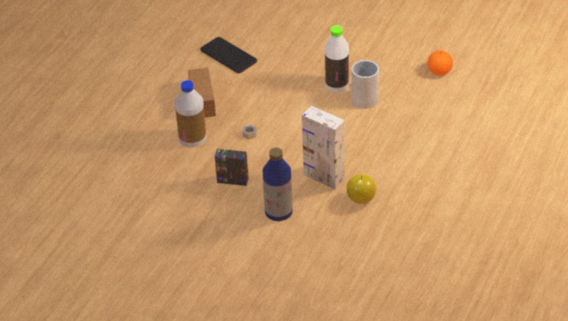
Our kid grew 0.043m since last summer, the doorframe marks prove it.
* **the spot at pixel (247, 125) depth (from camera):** 3.3m
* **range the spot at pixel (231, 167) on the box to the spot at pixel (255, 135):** 0.2m
